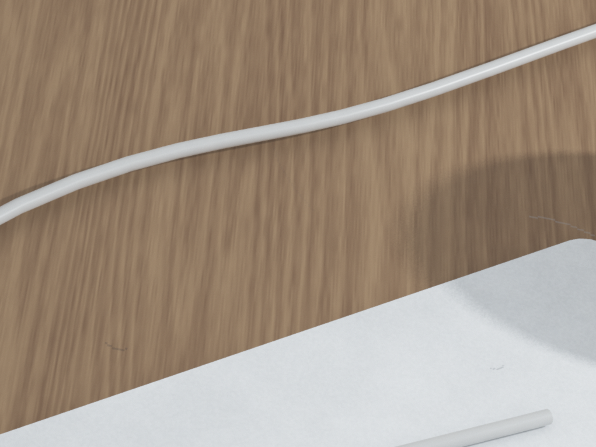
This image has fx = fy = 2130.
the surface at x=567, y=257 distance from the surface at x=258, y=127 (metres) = 0.074
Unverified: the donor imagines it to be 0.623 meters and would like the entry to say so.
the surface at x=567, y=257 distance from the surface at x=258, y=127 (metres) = 0.074
